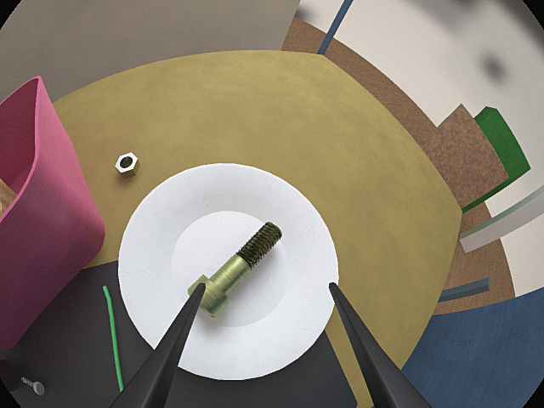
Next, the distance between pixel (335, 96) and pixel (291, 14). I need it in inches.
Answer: 15.4 inches
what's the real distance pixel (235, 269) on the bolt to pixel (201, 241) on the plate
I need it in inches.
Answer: 1.5 inches
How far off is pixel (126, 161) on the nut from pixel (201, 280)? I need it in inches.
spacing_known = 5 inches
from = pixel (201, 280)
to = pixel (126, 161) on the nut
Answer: 5 inches
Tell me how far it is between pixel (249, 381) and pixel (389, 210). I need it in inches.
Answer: 9.1 inches
